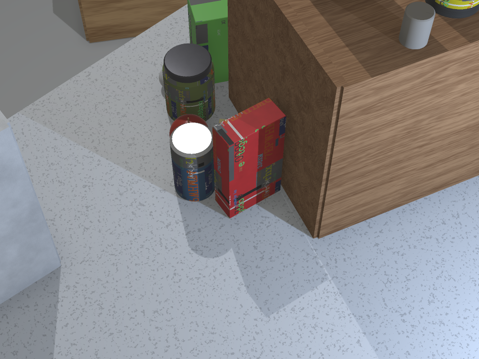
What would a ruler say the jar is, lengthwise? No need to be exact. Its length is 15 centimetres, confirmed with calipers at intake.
Along its longest axis, the jar measures 15 centimetres.
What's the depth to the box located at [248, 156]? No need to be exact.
The distance from the camera to the box located at [248, 156] is 143 centimetres.
